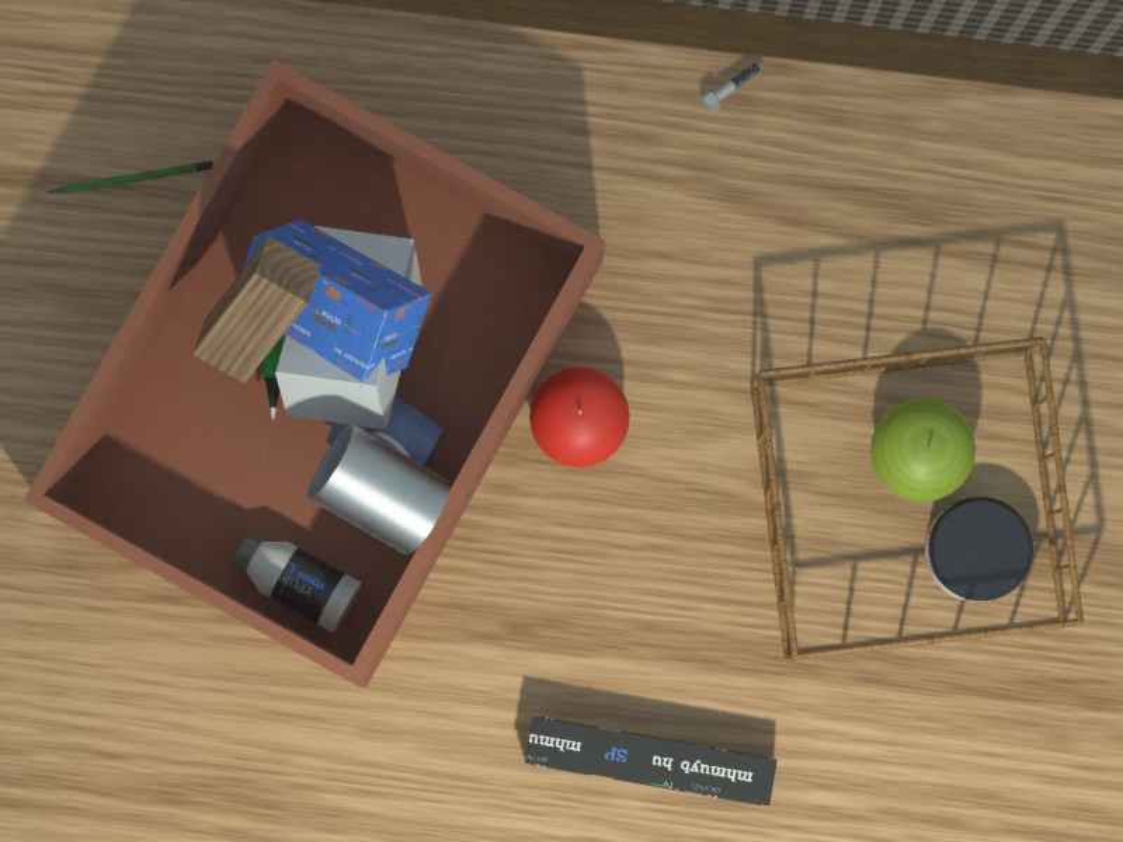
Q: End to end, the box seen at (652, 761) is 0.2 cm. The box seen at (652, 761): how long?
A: It looks closer to 0.2 m, so I'd double-check that 0.2 cm.
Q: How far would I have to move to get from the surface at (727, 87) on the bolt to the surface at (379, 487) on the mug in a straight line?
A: Approx. 0.46 m
